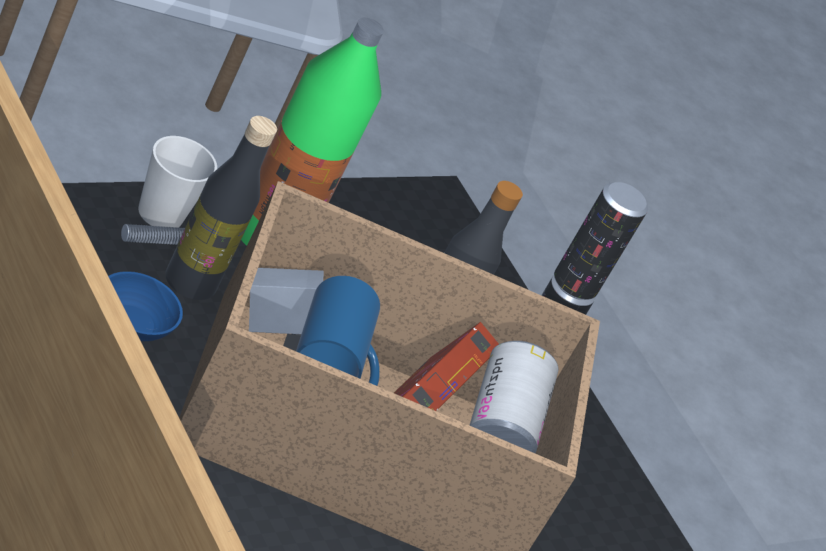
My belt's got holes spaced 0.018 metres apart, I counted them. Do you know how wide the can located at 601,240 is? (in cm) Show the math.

Distance: about 267.5 cm
Edges: (580, 228), (621, 253)
Span in pixels = sqrt((621 - 580)^2 + (253 - 228)^2) = 48 px
Focal length: about 2500 px
Physical span = distance * span in pixels / focal length = 267.5 * 48 / 2500 = 5.1 cm
